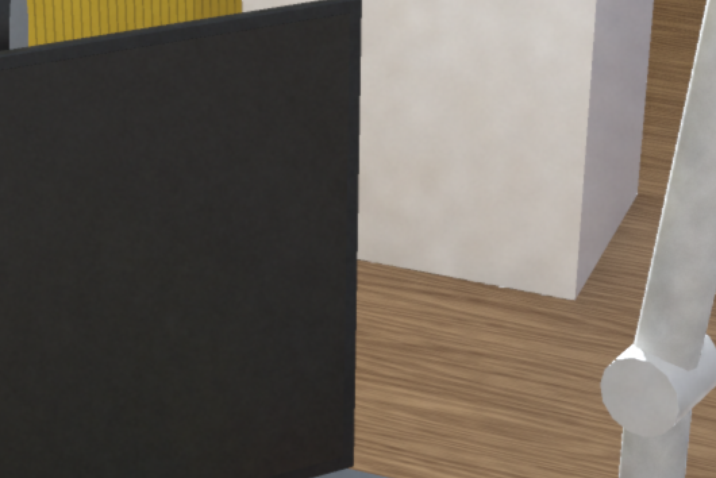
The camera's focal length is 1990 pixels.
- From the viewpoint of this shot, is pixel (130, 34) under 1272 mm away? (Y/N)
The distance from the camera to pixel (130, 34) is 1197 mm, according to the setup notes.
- Y
